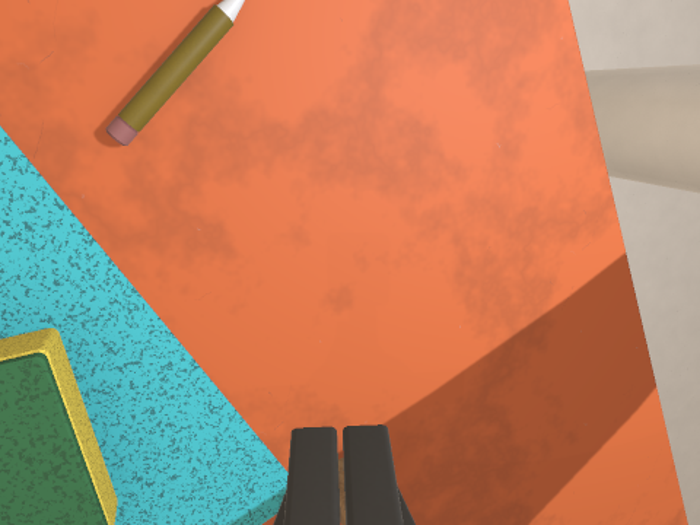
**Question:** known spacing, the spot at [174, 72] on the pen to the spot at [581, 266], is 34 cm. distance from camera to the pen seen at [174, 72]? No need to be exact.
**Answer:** ~29 cm

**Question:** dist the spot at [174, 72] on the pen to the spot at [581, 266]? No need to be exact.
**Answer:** 34 cm

